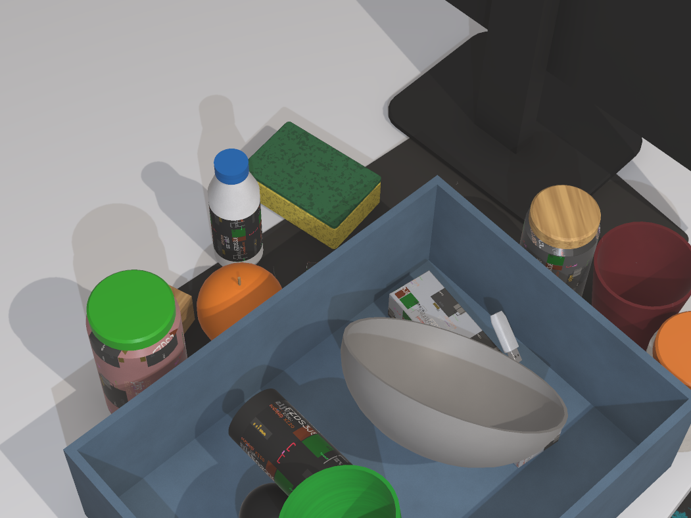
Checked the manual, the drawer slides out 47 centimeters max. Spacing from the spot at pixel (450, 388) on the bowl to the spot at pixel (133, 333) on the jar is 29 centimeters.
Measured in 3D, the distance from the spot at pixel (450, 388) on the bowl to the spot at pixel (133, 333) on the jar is 29 centimeters.
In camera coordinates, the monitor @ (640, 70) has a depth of 125.1 centimeters.
